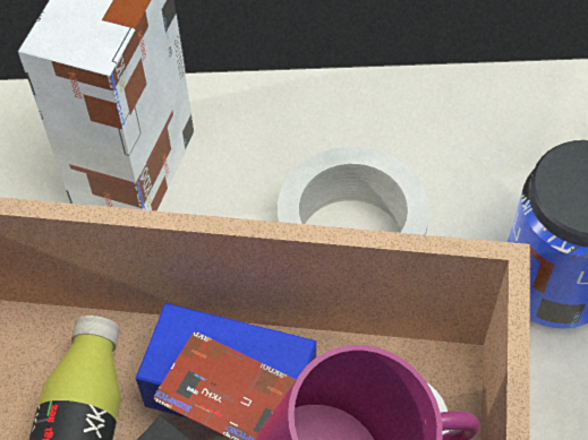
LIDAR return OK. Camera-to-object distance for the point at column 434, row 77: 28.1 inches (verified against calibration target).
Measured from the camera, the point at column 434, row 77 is 28.1 inches away.
